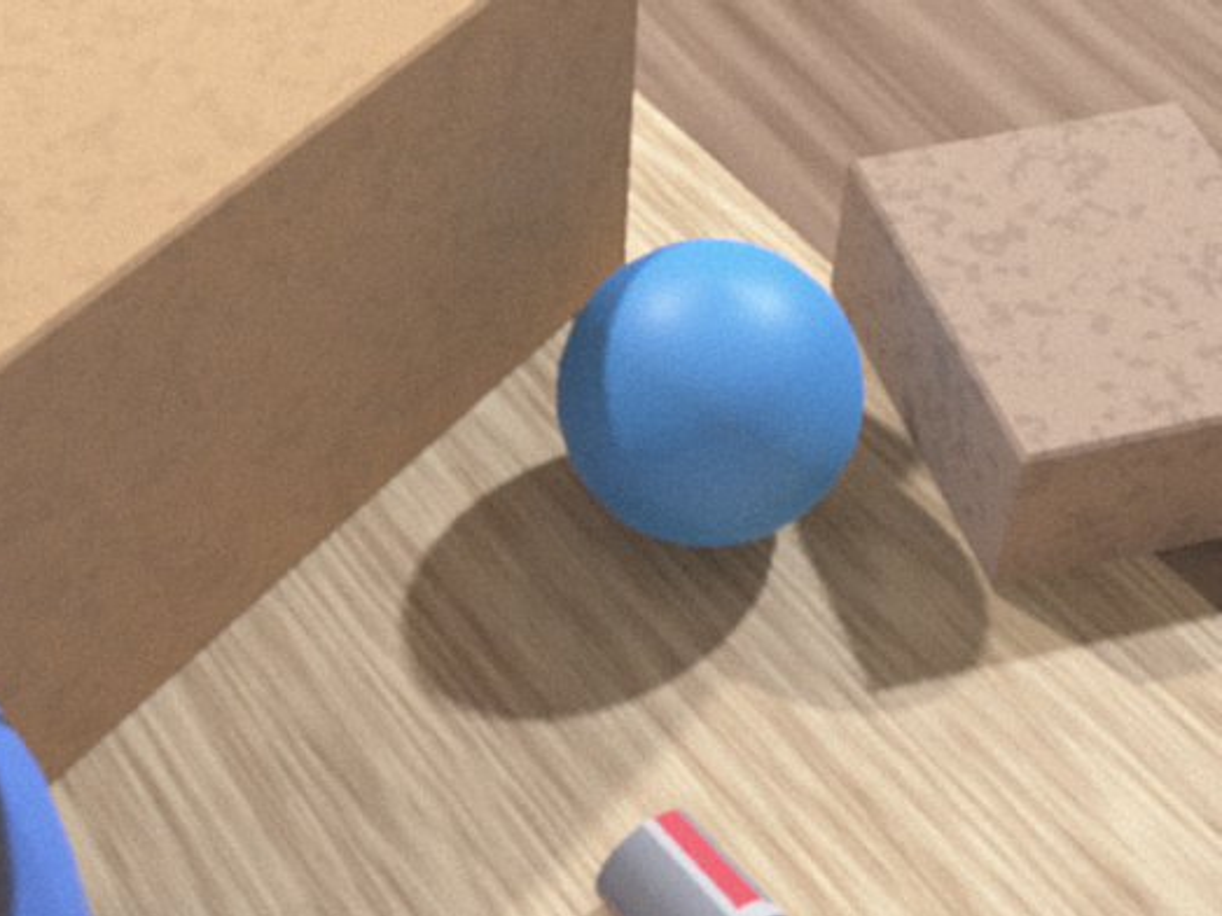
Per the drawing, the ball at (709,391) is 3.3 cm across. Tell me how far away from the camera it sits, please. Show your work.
Physical size ≈ 3.3 cm (as stated)
Edges: (557, 392), (863, 392)
Size in the image = 863 - 557 = 306 px
Focal length ≈ 2110 px
Depth = focal length × physical size / size in the image = 2110 × 3.3 / 306 = 22.8 cm
